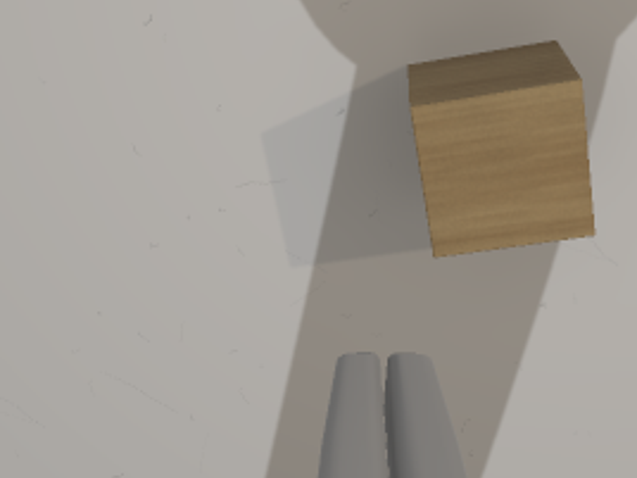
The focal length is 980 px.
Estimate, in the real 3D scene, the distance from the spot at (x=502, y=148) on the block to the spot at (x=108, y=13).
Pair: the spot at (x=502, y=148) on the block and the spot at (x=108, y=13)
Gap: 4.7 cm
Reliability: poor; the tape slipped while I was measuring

Roughly 9.8 cm

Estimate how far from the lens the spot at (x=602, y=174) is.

Roughly 23.9 cm

